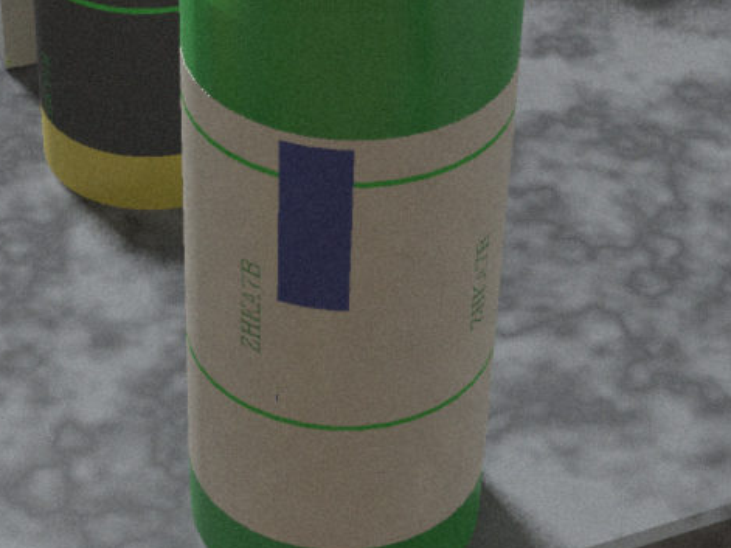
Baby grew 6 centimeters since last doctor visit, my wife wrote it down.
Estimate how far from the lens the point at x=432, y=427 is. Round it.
42 centimeters
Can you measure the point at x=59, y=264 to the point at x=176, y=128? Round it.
4 centimeters
